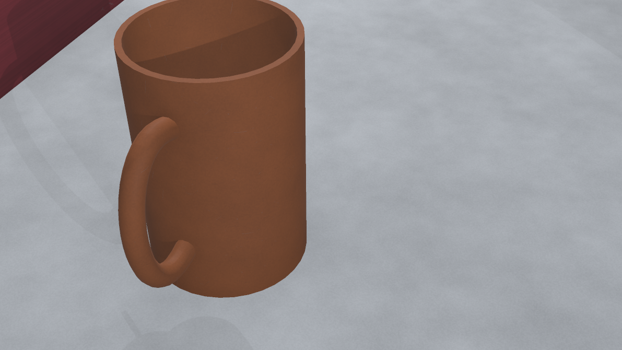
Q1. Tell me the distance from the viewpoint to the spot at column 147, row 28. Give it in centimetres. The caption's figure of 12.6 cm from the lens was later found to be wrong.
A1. About 32.9 cm

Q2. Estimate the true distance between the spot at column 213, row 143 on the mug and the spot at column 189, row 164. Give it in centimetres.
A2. About 1.5 cm

